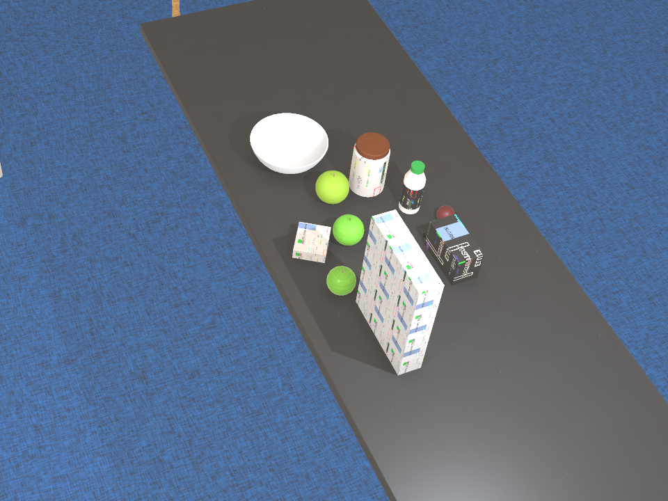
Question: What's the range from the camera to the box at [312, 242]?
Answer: I'd say 2.29 meters.

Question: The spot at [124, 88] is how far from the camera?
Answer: I'd say 3.88 meters.

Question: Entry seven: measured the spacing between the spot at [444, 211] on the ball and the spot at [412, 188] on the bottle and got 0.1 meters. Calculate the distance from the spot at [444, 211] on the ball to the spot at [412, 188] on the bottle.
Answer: Based on your figure, 0.1 meters.

